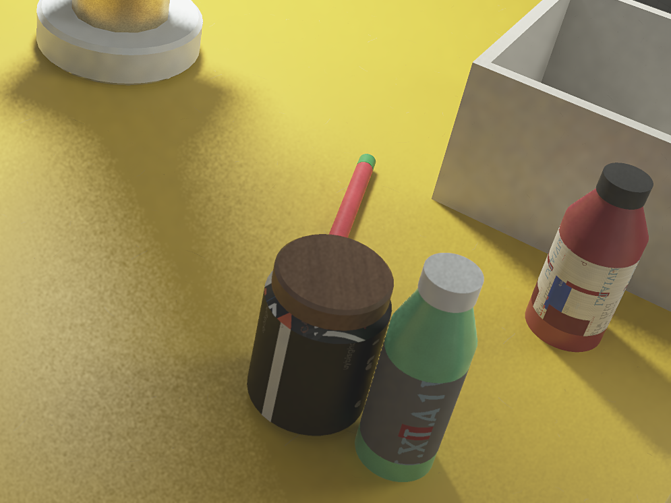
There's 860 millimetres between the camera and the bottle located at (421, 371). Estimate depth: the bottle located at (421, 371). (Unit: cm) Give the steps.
Depth: about 86.0 cm, as given
Answer: 86.0 cm
